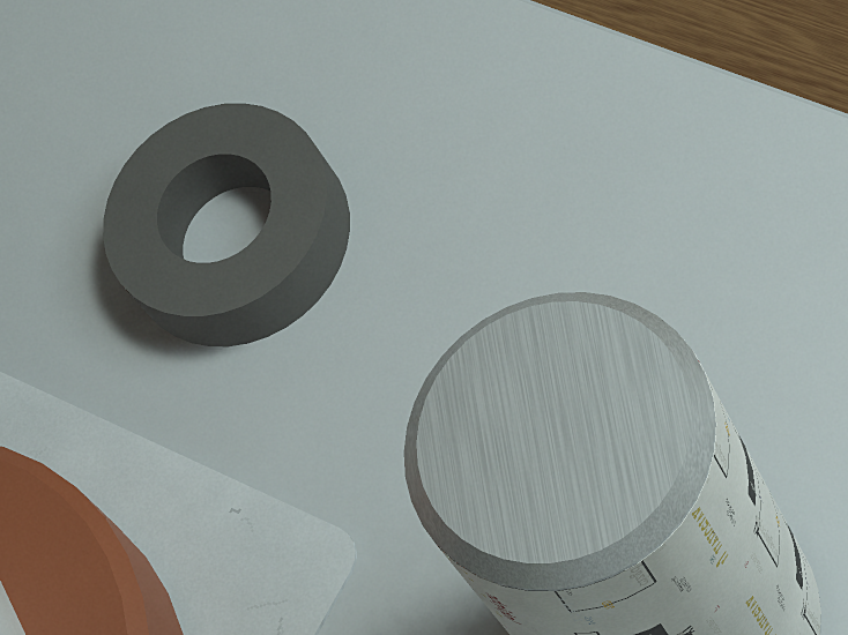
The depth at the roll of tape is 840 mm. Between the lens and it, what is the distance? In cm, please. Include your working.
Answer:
Depth = 84.0 cm (given)
No estimate is needed, so the answer is 84.0 cm.
